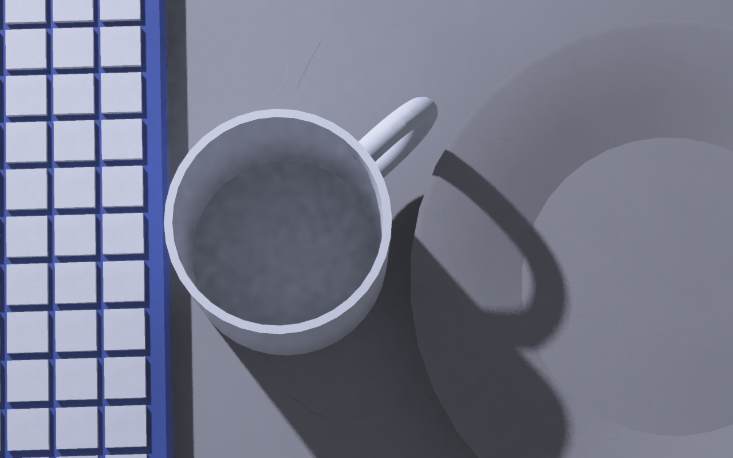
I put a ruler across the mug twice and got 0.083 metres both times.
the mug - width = 0.083 metres.
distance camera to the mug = 0.816 metres.
